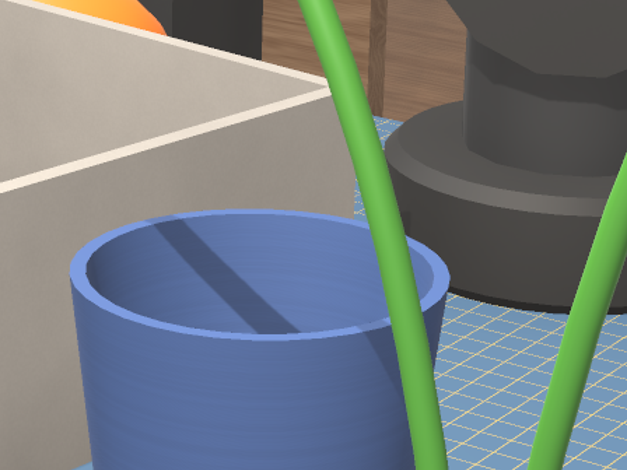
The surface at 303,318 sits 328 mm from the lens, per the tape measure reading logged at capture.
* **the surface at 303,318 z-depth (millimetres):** 328
